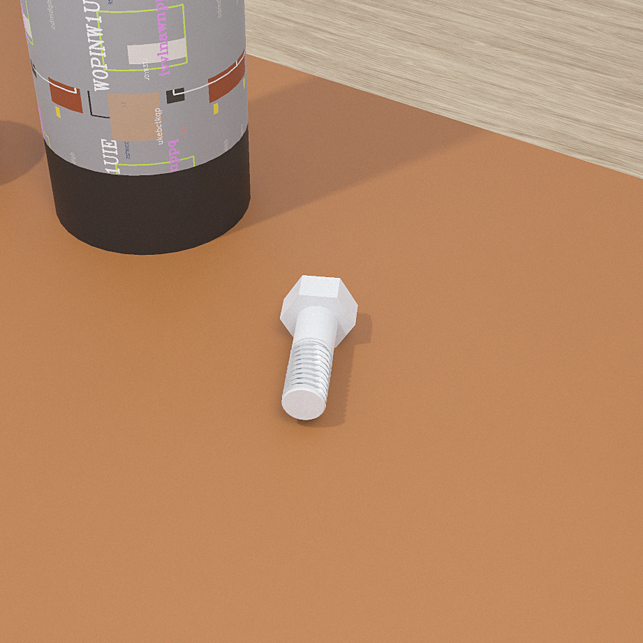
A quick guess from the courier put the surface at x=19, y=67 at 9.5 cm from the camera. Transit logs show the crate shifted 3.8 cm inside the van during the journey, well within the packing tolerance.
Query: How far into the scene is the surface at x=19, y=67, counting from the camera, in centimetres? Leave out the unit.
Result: 59.7
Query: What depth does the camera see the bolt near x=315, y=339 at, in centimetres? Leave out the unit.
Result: 40.1
